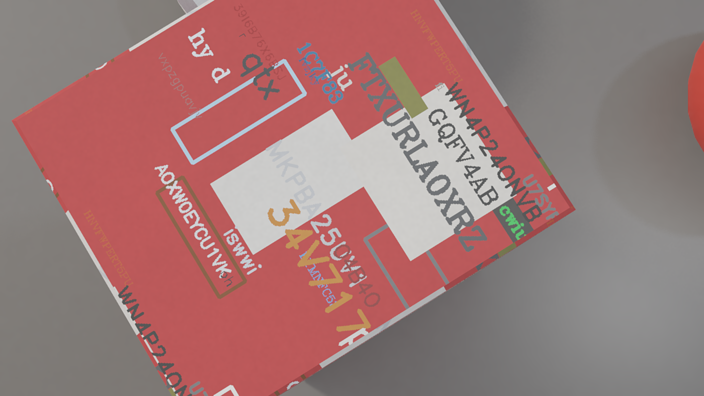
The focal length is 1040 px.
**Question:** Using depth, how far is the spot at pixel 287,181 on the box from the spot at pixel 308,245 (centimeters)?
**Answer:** 1.1 cm

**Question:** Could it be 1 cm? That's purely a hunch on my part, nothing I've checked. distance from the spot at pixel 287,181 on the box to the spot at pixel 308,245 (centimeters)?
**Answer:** 1.1 cm

